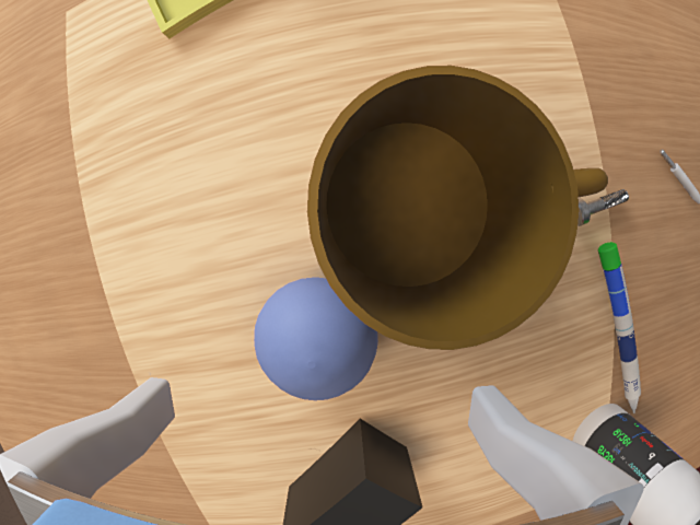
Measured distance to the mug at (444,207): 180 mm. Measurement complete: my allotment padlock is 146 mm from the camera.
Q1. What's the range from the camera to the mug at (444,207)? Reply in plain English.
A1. The depth is 180 mm.

